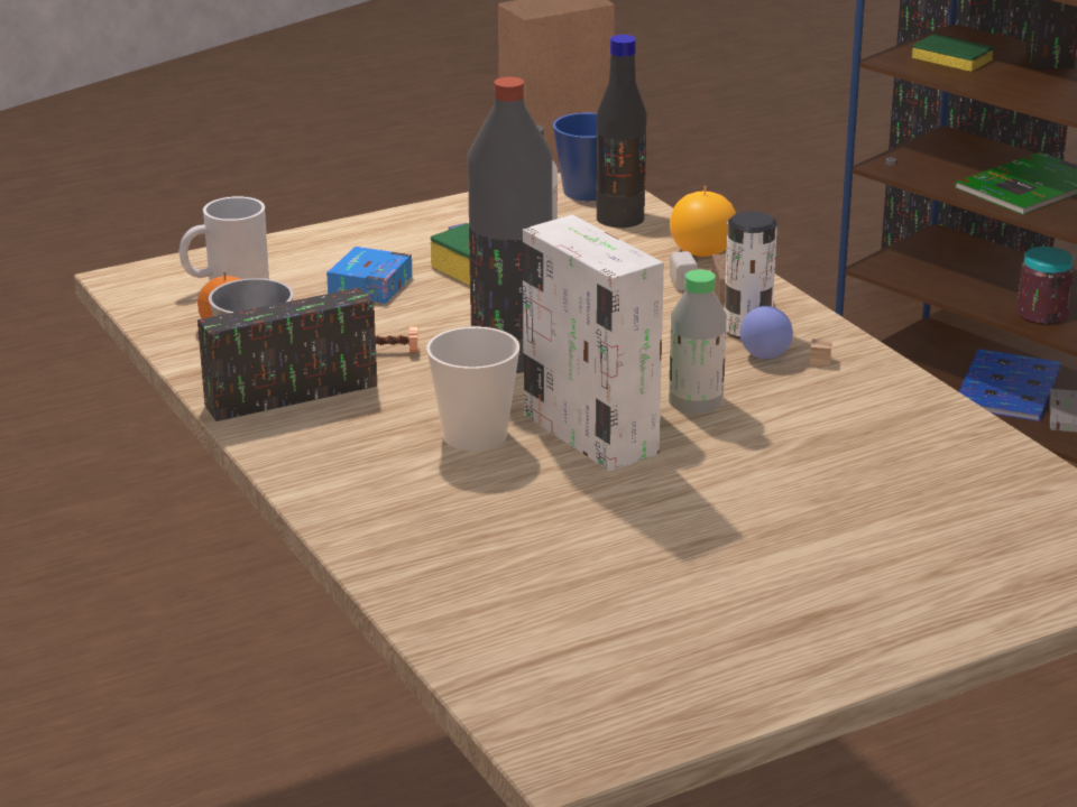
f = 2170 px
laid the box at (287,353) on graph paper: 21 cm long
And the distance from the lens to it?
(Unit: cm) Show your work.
Actual size ≈ 21.0 cm (as stated)
Endpoints: (202, 371), (375, 336)
Apparent size = sqrt((375 - 202)^2 + (371 - 336)^2) = 177 px
Depth = focal length * actual size / apparent size = 2170 * 21.0 / 177 = 257.5 cm
